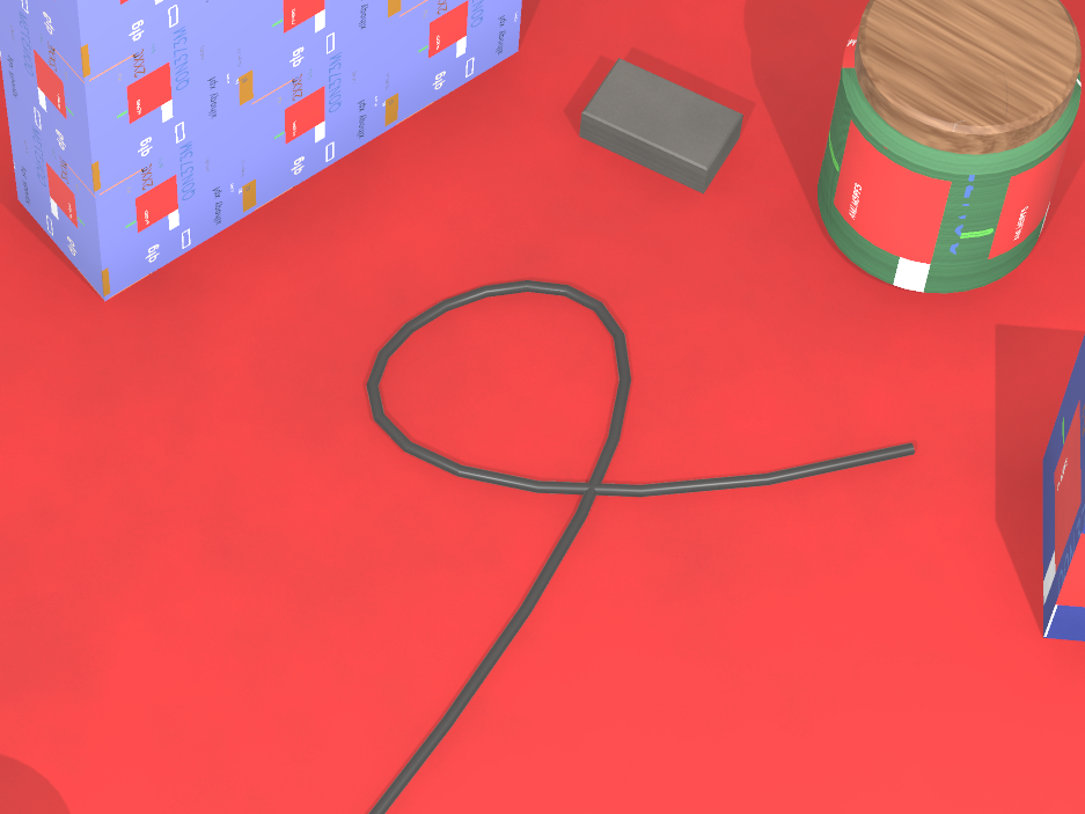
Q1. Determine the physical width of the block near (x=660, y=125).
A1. 3.1 cm

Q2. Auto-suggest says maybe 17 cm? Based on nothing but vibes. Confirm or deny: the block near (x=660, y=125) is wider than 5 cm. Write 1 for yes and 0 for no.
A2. 0

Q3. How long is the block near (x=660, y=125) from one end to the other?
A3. 5.3 cm

